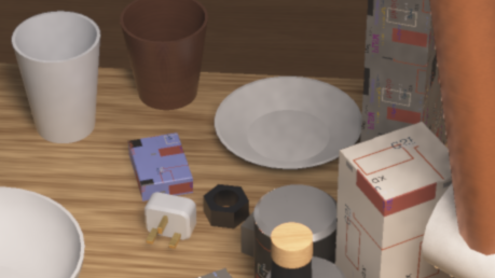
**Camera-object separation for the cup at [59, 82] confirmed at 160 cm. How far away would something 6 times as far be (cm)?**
That would be 960 cm.

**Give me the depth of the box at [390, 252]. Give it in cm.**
129 cm from the camera.

